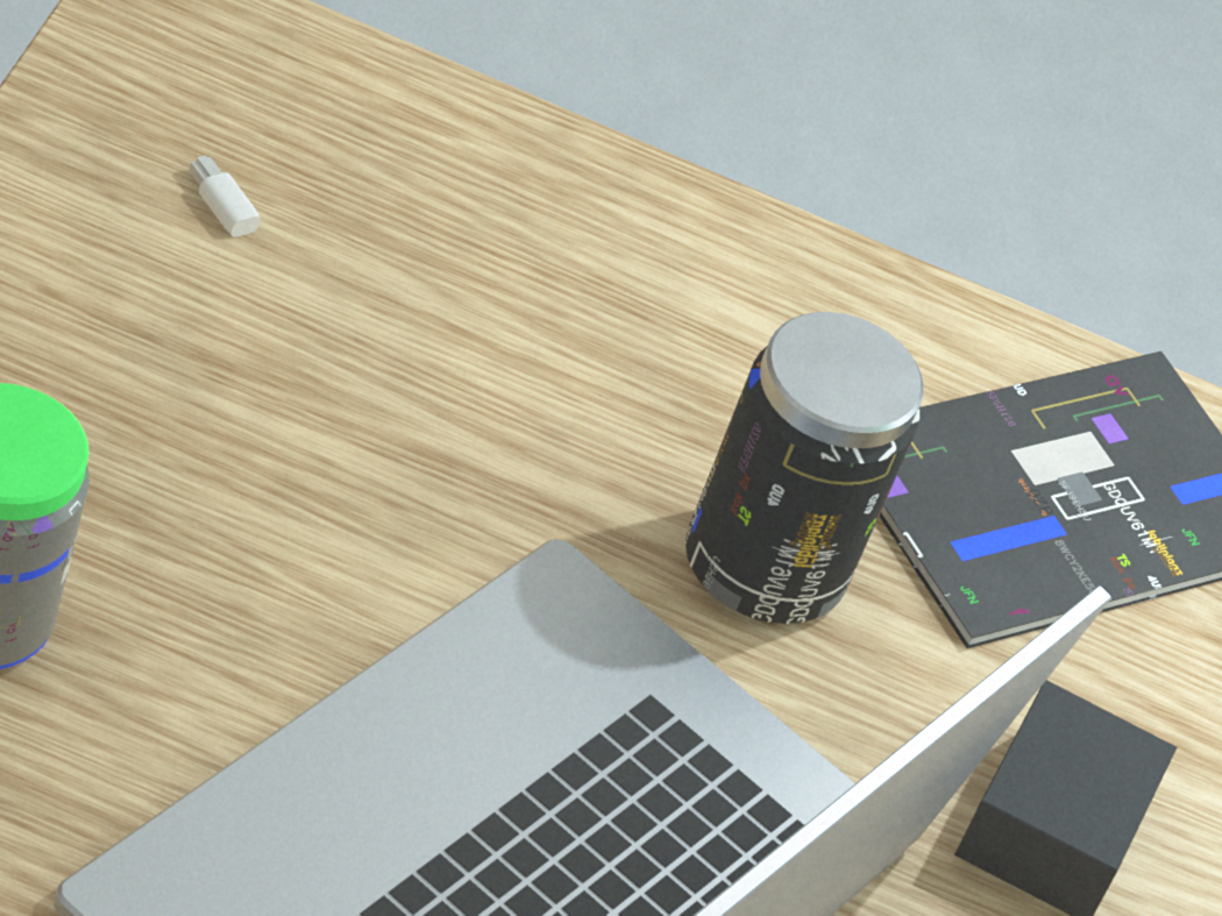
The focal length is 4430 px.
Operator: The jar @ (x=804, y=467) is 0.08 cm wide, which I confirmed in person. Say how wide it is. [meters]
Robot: About 0.08 metres, going by the photo. Is 0.08 cm a typo?
